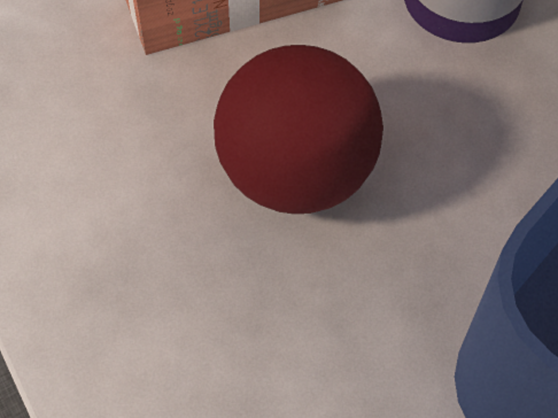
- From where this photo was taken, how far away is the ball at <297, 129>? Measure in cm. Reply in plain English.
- The range from the camera to the ball at <297, 129> is 37.7 centimeters.
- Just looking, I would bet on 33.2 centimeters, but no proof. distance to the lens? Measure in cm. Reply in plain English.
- Seen from the camera, the ball at <297, 129> lies at a depth of 37.7 centimeters.
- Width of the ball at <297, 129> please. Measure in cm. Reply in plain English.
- The physical width of the ball at <297, 129> comes out to 6.4 centimeters.
